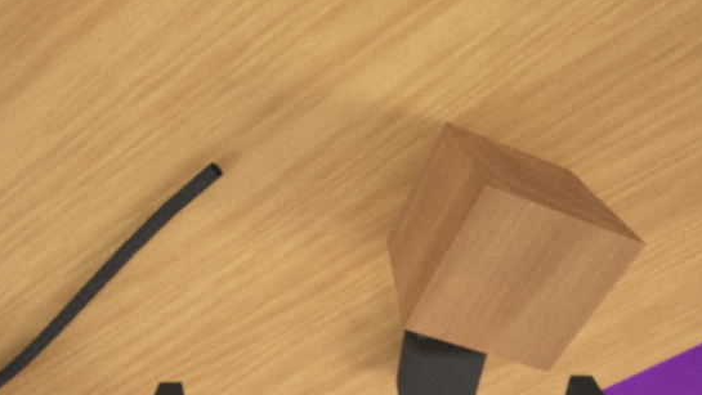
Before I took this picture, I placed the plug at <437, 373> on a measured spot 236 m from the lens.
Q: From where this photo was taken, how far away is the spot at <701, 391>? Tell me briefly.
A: Estimated at 571 mm.
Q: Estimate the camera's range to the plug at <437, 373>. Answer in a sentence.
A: About 236 mm, going by the photo. Is 236 m a typo?
